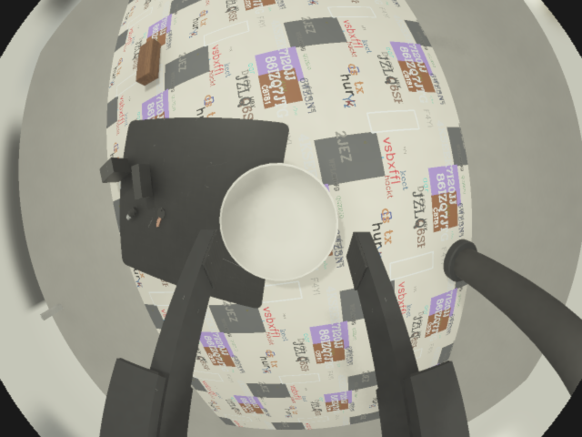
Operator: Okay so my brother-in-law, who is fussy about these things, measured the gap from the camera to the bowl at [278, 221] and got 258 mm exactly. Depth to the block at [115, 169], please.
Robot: 230 mm
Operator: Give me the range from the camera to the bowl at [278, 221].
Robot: 258 mm
